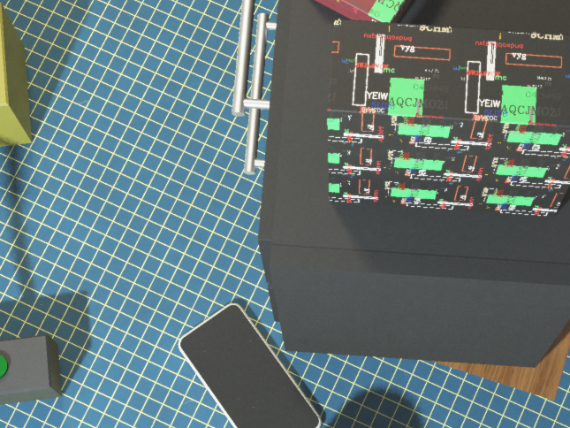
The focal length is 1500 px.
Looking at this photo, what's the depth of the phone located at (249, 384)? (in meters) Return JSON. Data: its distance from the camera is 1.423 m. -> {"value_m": 1.423}
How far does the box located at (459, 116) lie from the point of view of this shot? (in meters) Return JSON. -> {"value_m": 0.929}
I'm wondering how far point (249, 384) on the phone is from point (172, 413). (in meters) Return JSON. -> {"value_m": 0.078}
